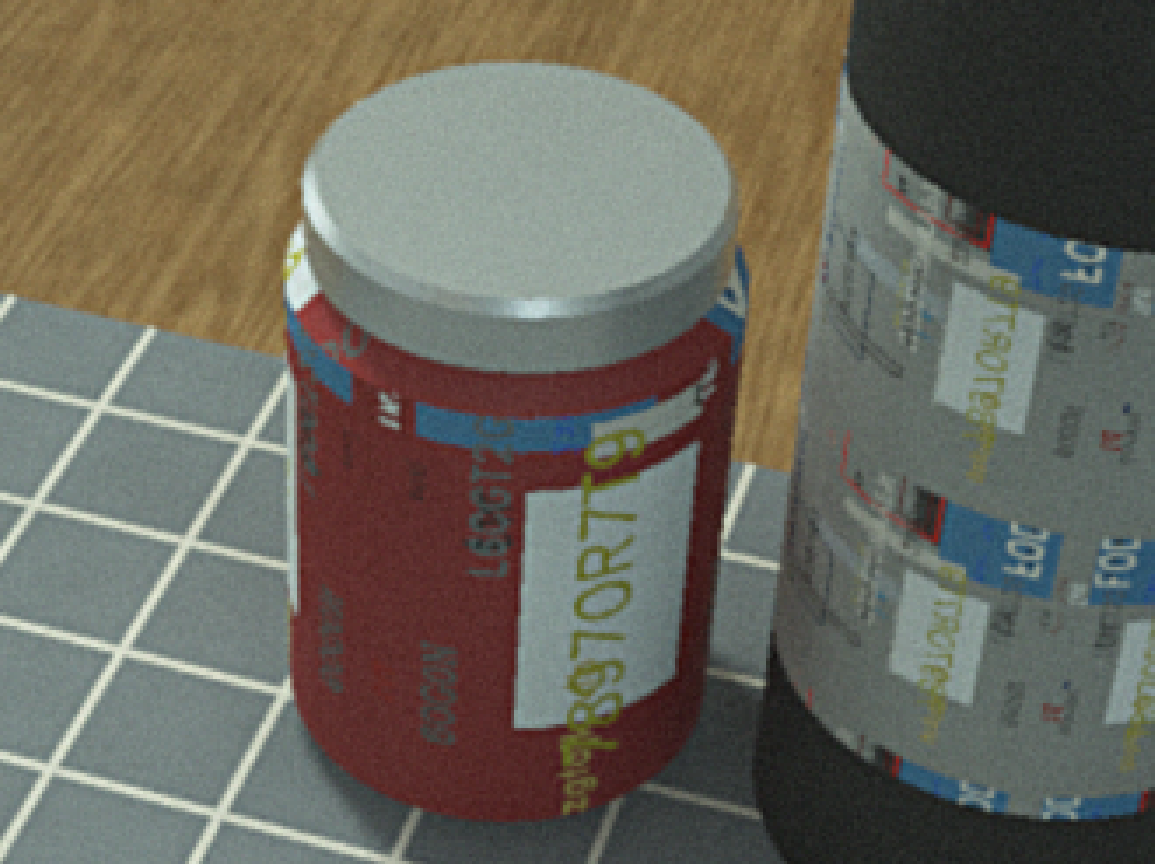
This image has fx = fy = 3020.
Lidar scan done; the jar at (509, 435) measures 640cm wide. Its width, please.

I think there's been a mix-up: it looks like 7.6cm, not 640cm.

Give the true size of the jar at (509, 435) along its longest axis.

Roughly 13.4cm.

